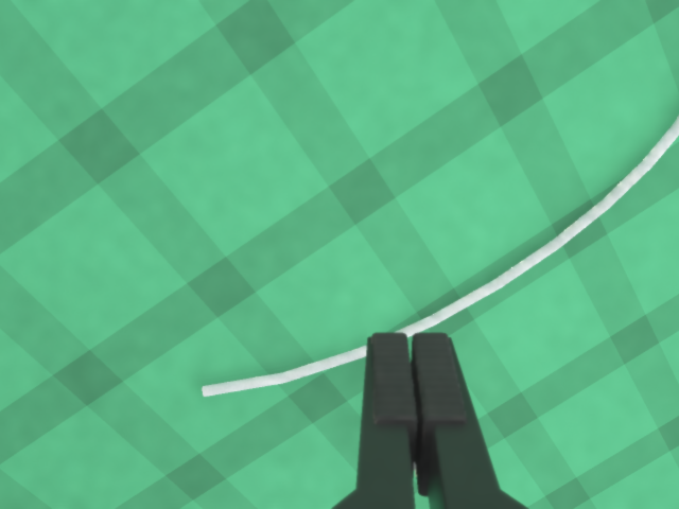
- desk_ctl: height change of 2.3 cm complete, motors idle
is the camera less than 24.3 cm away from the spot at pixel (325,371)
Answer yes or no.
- Yes.
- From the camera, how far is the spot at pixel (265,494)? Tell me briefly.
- It's roughly 22 cm from the lens.
